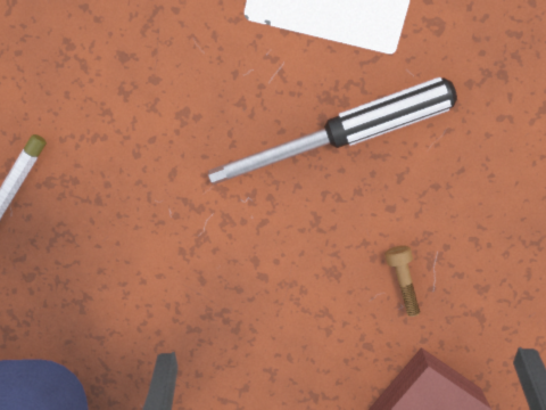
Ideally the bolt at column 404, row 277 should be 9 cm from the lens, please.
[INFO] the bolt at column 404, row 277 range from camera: 35 cm
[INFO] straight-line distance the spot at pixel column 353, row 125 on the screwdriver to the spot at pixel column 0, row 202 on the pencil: 21 cm
